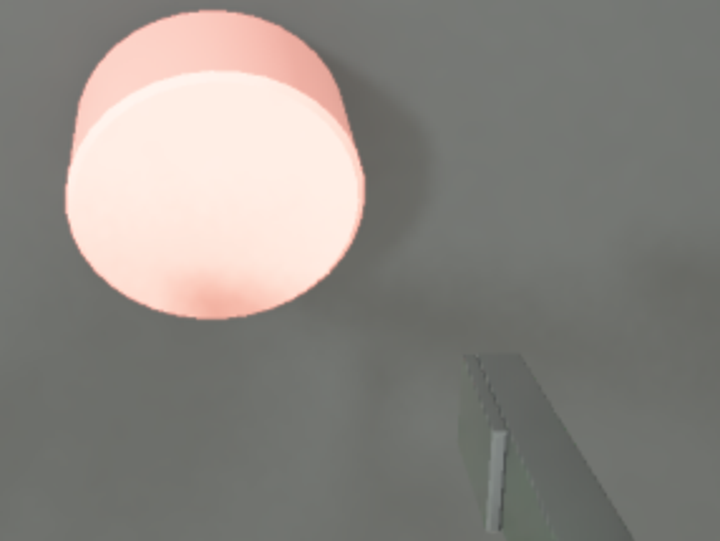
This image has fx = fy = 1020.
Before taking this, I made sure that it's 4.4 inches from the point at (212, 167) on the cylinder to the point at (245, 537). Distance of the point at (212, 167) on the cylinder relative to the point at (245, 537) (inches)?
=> It comes to 4.4 inches.
